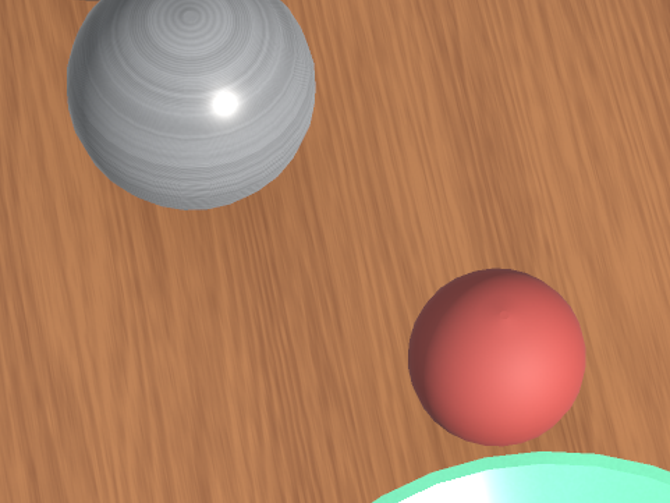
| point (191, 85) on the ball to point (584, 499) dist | 0.125 m |
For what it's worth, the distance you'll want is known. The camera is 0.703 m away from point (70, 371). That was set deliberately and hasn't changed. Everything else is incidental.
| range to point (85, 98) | 0.691 m |
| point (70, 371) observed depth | 0.703 m |
